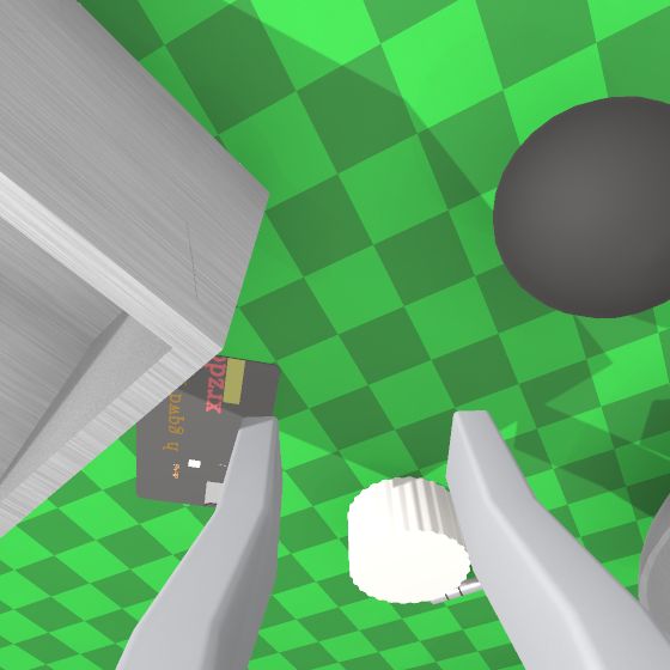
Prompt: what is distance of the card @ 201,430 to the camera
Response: Approx. 22.3 cm.

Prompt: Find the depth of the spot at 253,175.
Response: Approx. 16.7 cm.

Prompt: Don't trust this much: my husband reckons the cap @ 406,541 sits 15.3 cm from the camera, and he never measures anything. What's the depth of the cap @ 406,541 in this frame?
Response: Approx. 22 cm.

